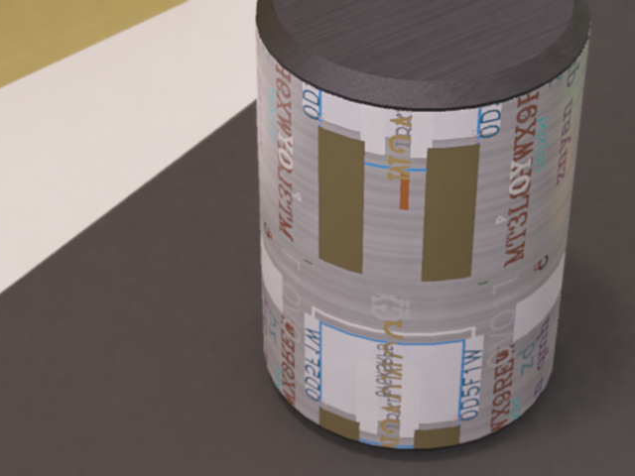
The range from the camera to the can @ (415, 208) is 39 cm.
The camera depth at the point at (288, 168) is 40 cm.
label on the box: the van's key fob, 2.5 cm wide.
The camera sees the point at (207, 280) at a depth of 50 cm.
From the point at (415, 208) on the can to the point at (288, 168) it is 3 cm.
